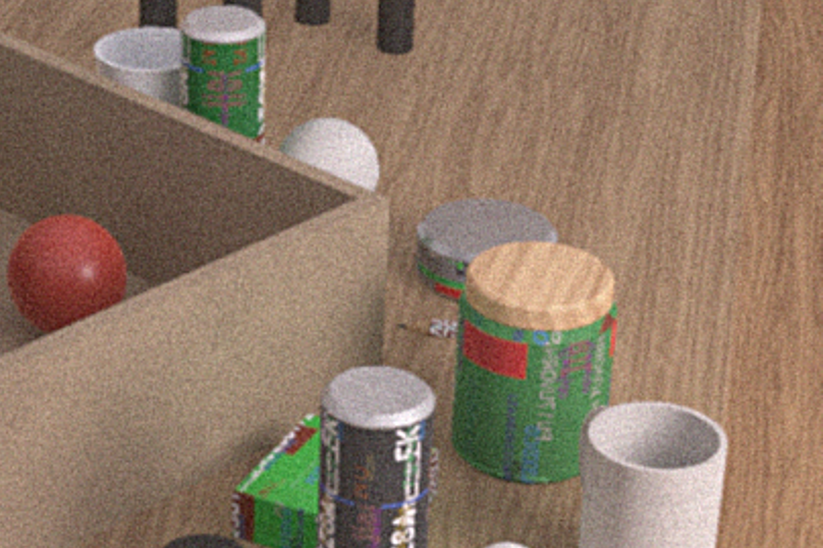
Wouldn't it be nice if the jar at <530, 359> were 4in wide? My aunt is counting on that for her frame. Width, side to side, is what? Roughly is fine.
3in

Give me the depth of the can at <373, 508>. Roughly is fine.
46in

